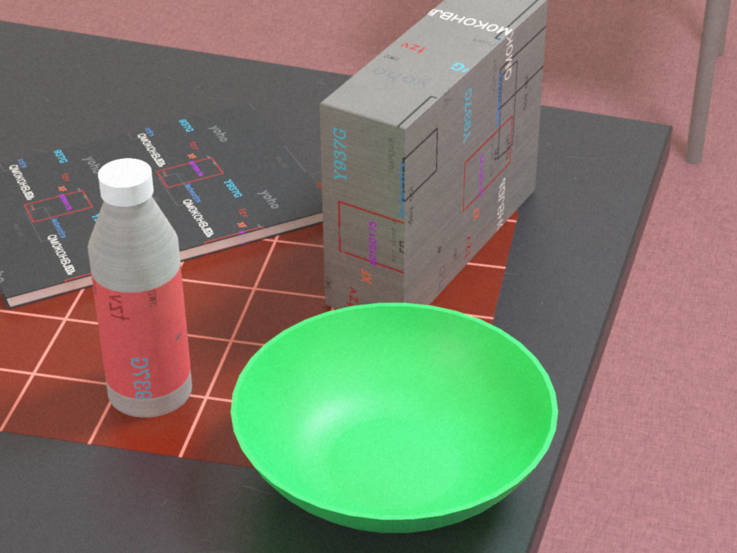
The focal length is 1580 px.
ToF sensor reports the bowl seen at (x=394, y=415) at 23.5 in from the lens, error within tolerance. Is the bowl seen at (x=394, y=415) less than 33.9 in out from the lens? Yes
